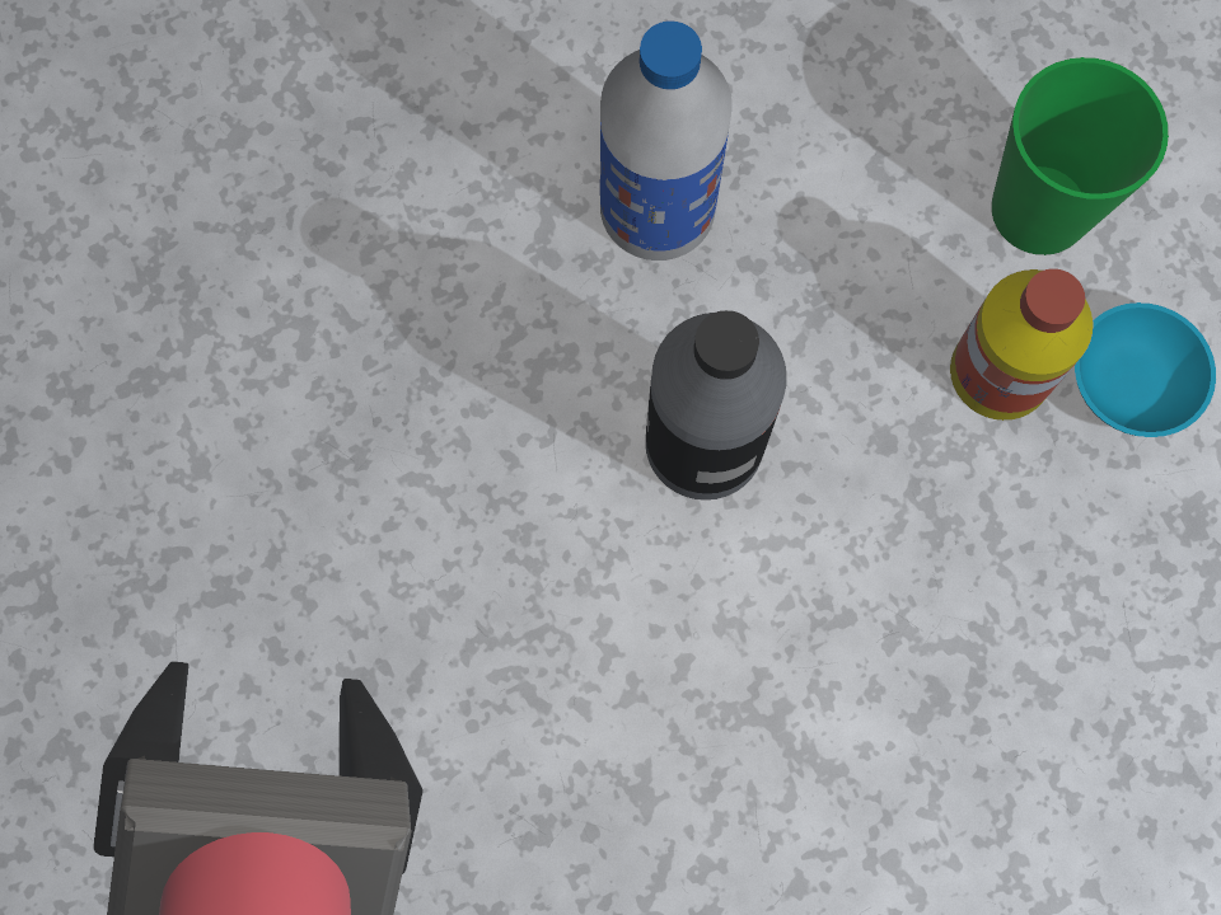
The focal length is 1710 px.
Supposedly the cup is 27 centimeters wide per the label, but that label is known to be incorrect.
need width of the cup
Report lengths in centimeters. Approx. 7.9 centimeters
